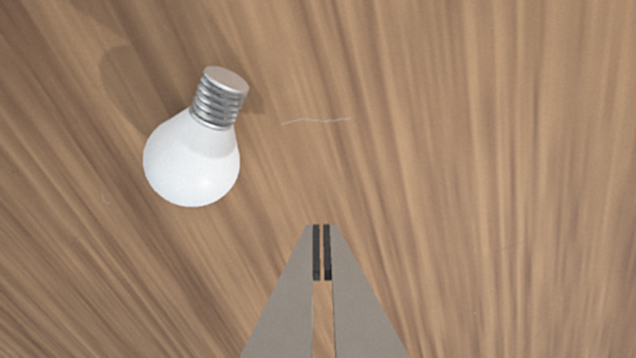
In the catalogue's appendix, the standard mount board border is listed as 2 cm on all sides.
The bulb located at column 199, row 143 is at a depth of 10 cm.
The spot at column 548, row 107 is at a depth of 12 cm.
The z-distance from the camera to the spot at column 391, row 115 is 12 cm.
